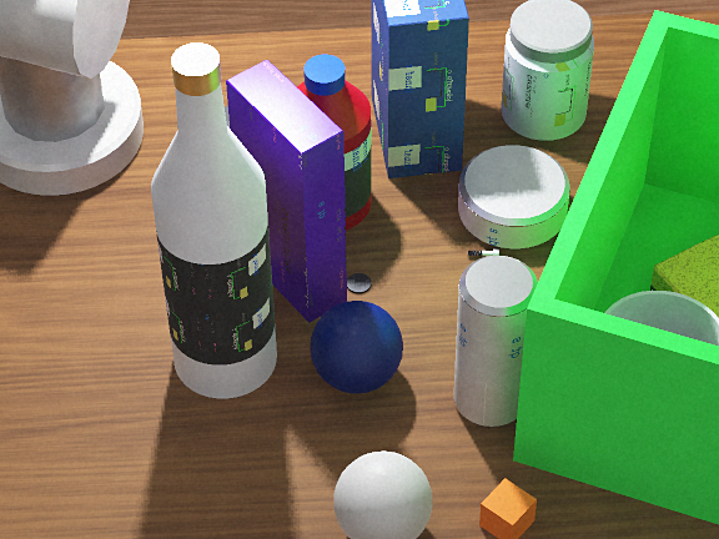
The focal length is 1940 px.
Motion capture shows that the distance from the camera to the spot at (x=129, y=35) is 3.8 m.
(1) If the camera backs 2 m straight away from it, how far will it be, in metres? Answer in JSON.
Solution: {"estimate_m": 5.8}
